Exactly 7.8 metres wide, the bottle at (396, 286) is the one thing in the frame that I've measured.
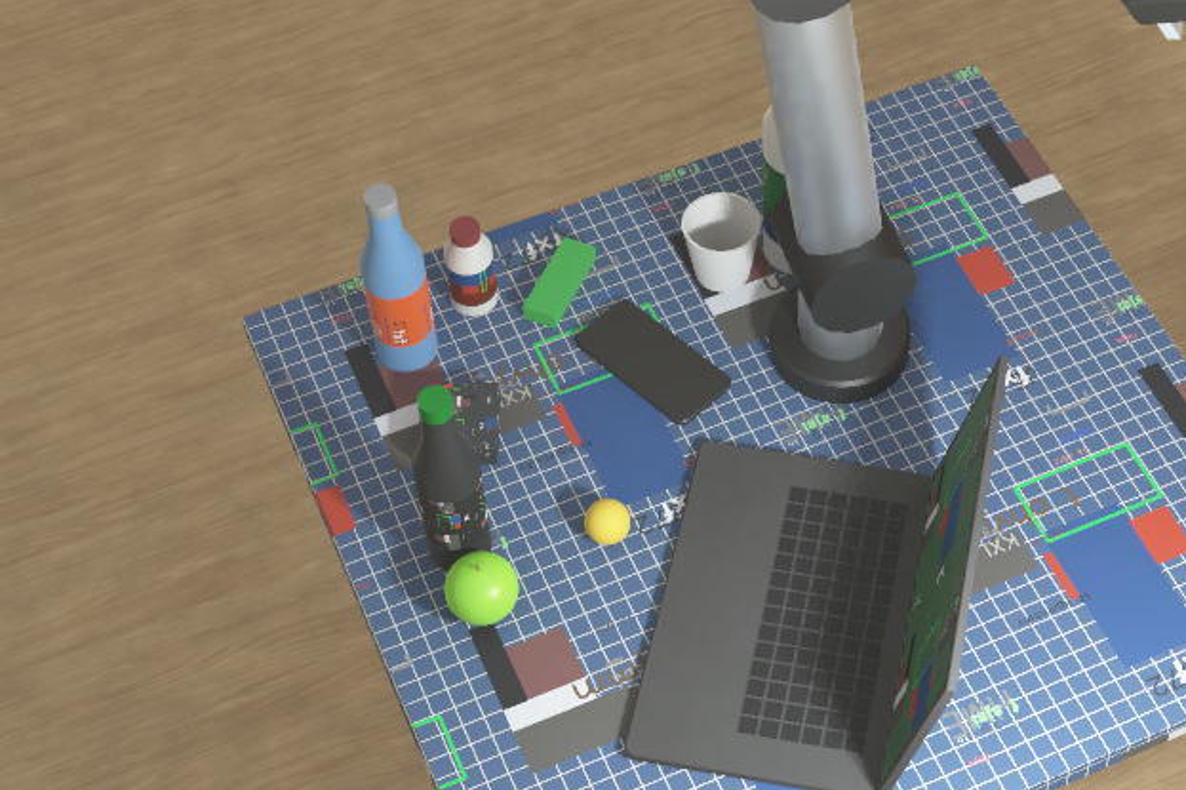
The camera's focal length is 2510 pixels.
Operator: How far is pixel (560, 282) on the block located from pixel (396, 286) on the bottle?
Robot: 0.21 metres
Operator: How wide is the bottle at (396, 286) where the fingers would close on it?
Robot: Roughly 0.06 metres. The 7.8 metres figure must have the wrong number or unit.
